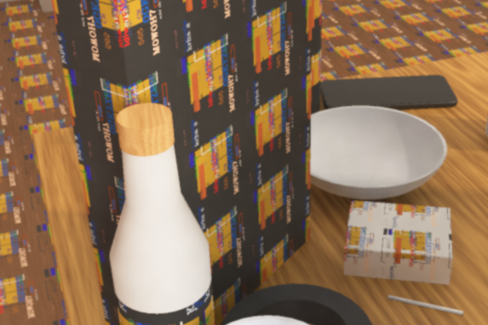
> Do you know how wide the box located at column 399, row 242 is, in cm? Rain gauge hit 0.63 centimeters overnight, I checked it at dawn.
Roughly 8.6 centimeters
